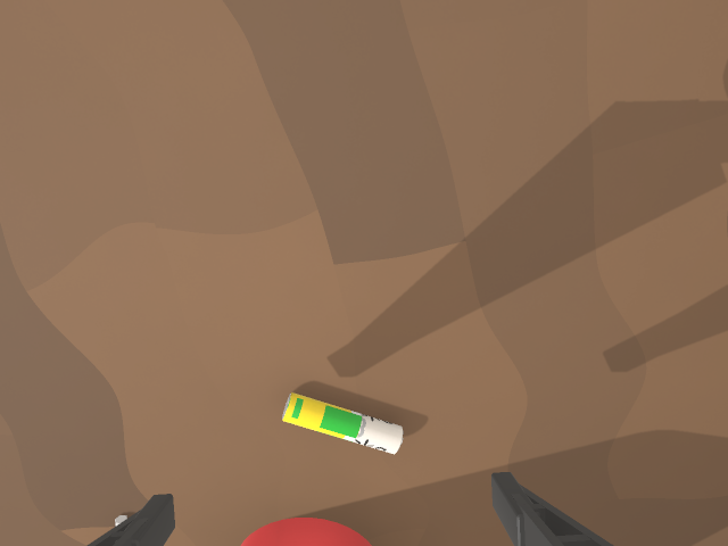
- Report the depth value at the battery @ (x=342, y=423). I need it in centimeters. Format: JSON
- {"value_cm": 18.4}
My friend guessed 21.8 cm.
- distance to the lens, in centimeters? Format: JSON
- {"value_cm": 18.4}
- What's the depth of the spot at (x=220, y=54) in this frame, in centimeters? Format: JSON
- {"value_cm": 14.5}
